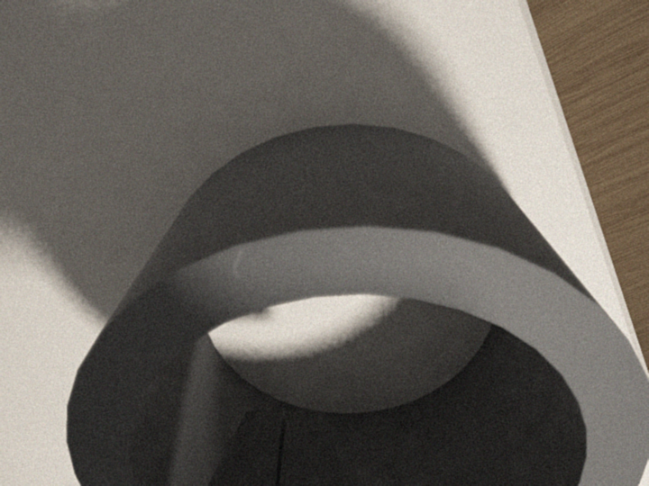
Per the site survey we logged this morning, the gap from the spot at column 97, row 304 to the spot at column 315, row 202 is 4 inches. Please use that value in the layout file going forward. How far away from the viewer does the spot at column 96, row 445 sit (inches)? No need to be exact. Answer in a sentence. The depth is 4 inches.
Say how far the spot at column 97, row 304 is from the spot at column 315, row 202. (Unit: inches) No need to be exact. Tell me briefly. 4 inches
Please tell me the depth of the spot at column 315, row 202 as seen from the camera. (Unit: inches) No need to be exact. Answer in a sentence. That's 3 inches.
